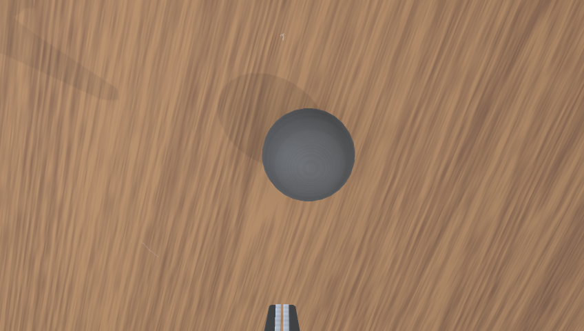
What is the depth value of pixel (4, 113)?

About 27.4 cm.

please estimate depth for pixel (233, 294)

About 31.6 cm.

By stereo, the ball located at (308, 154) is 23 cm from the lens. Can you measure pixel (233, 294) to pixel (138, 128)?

About 14.3 cm.

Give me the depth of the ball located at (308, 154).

23 cm.

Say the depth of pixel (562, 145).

About 28.9 cm.

